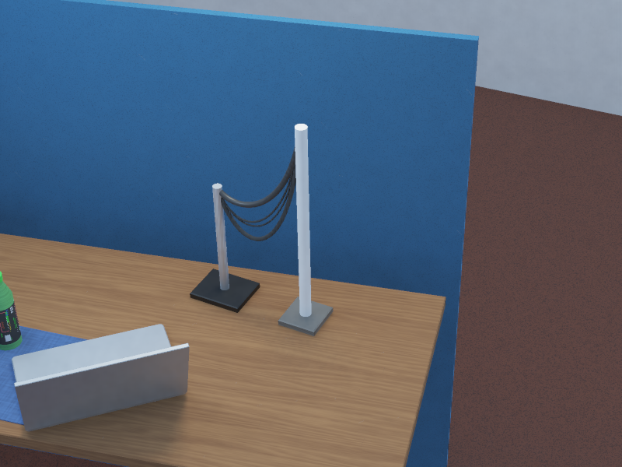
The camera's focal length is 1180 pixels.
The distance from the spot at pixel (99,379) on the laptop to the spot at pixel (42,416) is 0.5 feet.
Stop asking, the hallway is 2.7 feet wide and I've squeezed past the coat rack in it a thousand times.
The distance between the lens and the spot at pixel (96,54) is 8.3 feet.
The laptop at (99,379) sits 6.8 feet from the camera.
